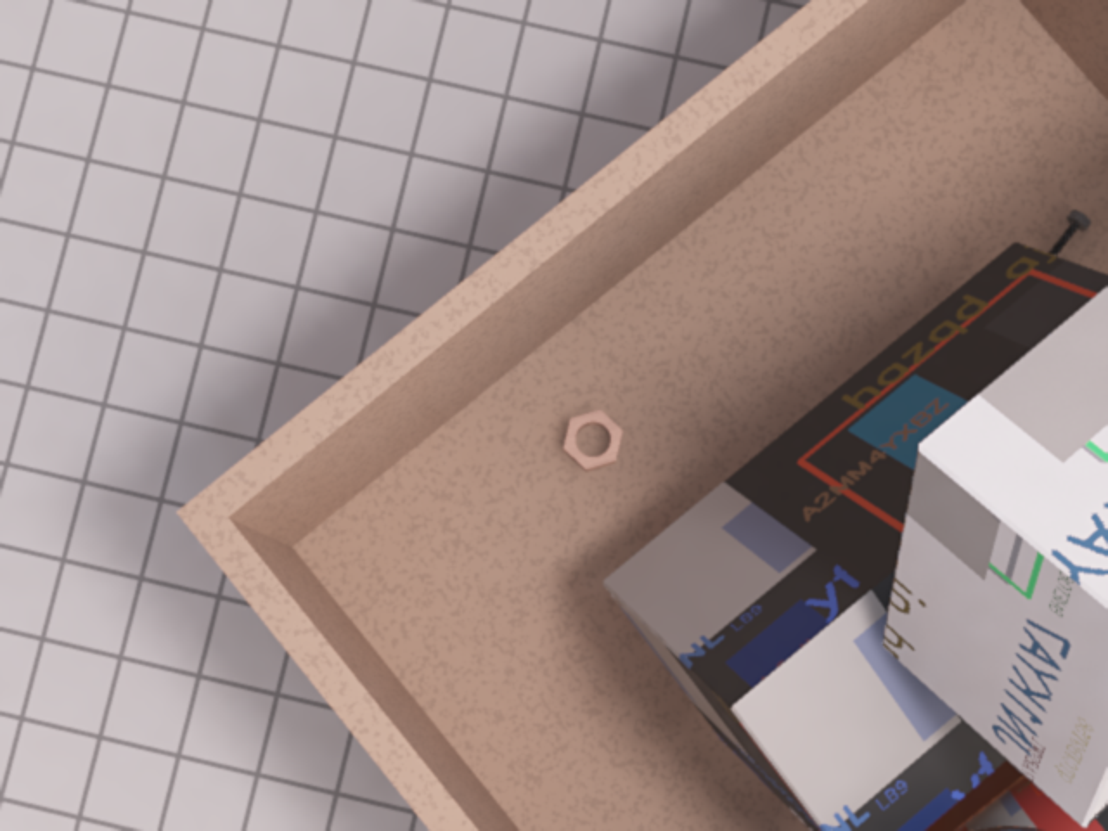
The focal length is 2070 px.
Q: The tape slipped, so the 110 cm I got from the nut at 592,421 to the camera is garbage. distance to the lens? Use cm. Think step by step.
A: True span ≈ 1.8 cm
Edges: (572, 419), (613, 461)
Span in pixels = sqrt((613 - 572)^2 + (461 - 419)^2) = 59 px
Distance from the camera = focal length * true span / span in pixels = 2070 * 1.8 / 59 = 63.2 cm
